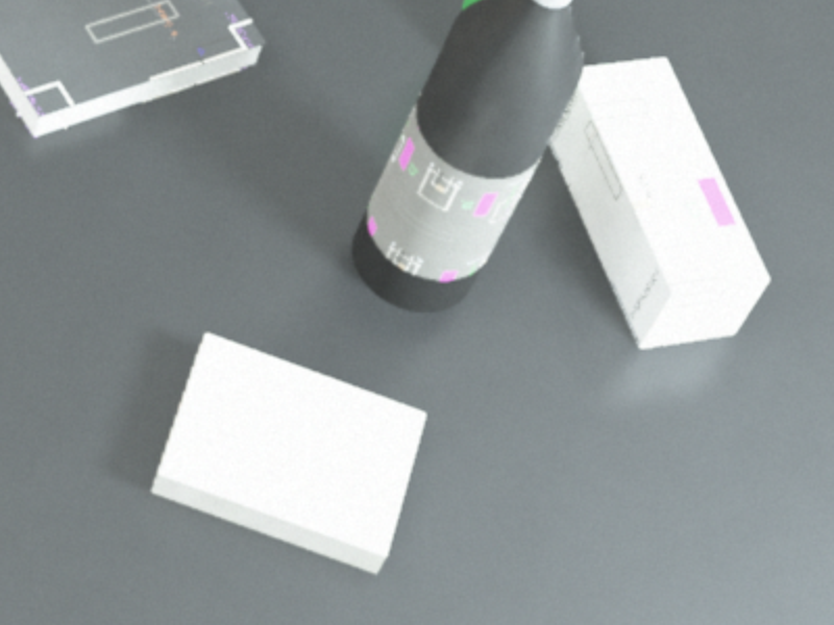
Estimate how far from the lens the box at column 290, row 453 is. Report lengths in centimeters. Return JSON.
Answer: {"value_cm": 215}
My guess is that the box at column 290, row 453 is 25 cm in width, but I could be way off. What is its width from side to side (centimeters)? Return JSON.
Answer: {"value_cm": 15}
